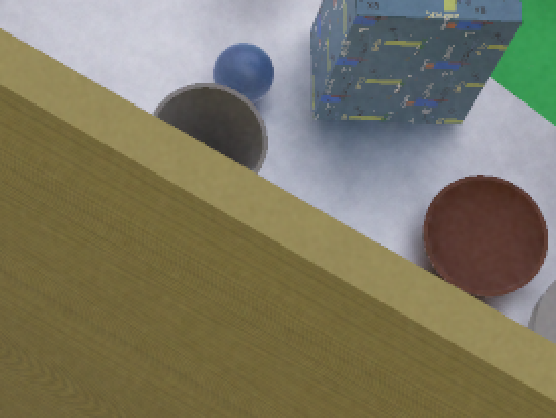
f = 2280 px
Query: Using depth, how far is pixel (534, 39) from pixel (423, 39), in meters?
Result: roughly 0.19 metres
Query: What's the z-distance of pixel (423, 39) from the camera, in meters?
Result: roughly 1.37 metres
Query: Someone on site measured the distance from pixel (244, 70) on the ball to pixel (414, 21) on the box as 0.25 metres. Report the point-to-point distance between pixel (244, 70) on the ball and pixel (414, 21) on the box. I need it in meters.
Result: 0.25 metres
